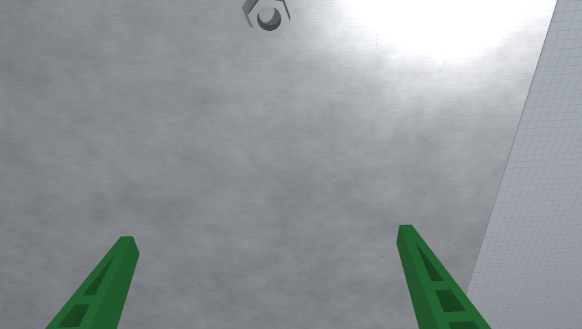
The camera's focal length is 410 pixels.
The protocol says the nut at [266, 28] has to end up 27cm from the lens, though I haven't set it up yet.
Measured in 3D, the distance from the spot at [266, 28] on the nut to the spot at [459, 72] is 19.2cm.
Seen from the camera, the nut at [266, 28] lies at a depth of 36cm.
